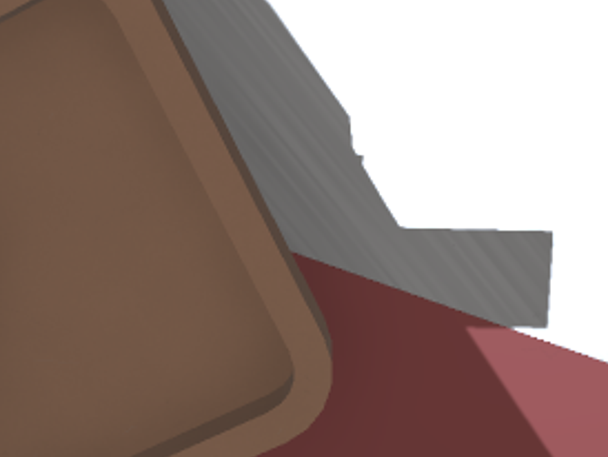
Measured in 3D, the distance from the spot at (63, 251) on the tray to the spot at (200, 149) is 3.5 centimetres.
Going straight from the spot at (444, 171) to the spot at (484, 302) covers 2.6 centimetres.
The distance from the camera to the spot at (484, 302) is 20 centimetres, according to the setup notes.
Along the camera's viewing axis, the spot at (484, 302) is 20 centimetres out.
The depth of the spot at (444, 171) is 19.5 centimetres.
